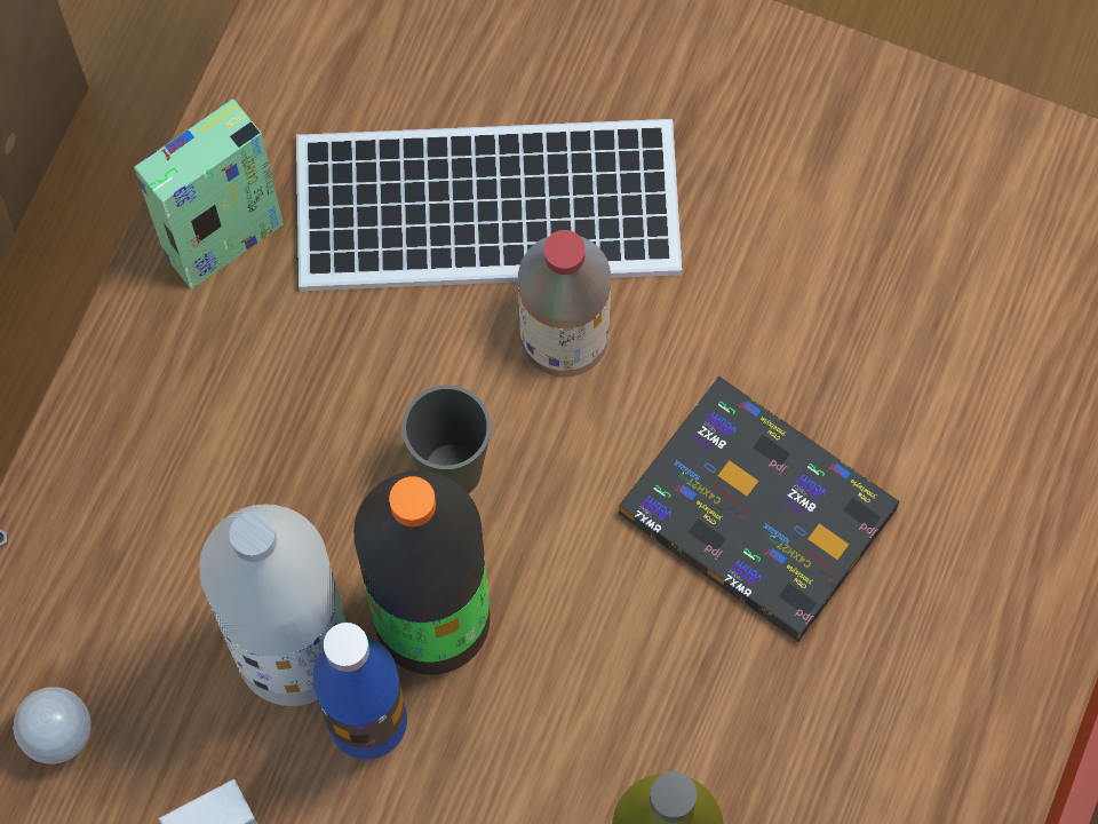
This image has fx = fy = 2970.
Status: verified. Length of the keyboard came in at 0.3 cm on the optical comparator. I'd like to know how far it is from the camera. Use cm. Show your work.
0.3 cm can't be right, so I'll go by the picture.
True size ≈ 29.9 cm
Edge pixels: (298, 213), (676, 196)
Apparent size = √((676 − 298)² + (213 − 196)²) = 378 px
Depth = focal length × true size / apparent size = 2970 × 29.9 / 378 = 234.9 cm
